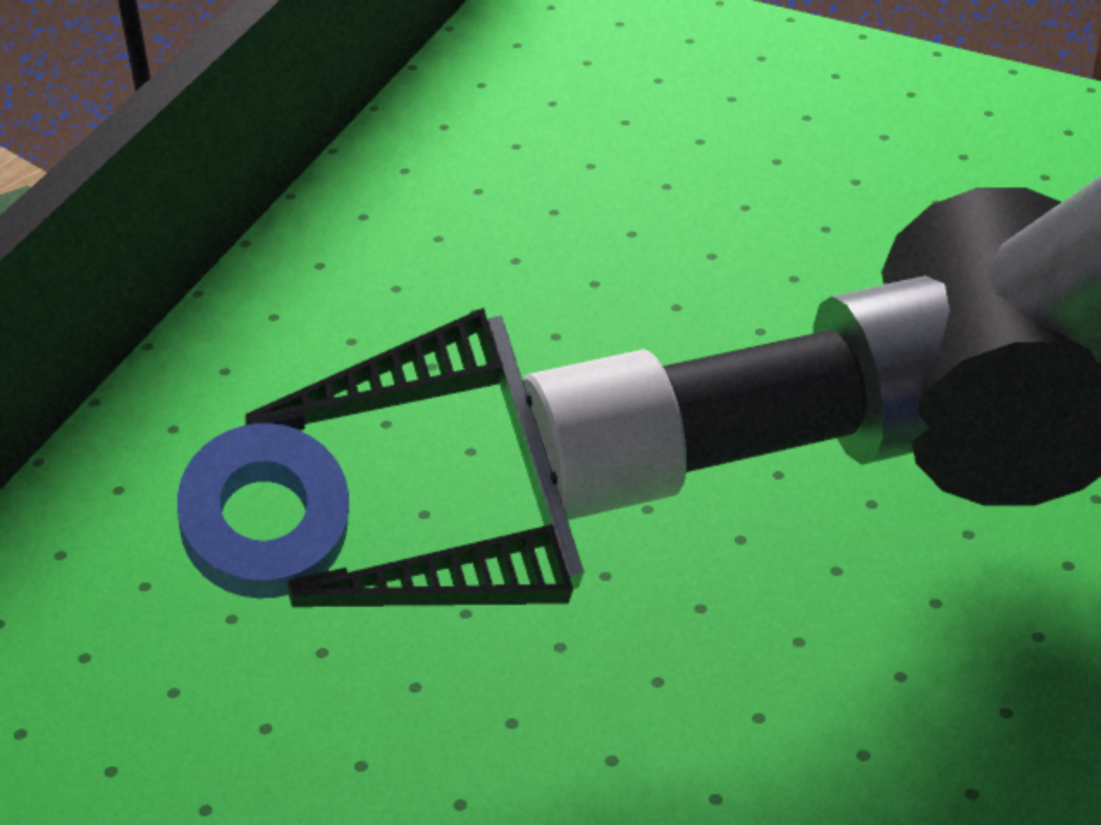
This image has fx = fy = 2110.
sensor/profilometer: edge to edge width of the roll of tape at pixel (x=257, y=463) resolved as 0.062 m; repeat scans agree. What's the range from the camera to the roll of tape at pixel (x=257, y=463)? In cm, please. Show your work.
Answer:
Physical size = 6.2 cm (from the question)
Edge pixels: (178, 510), (348, 510)
Apparent size = 348 - 178 = 170 px
Depth = focal length * physical size / apparent size = 2110 * 6.2 / 170 = 77.0 cm
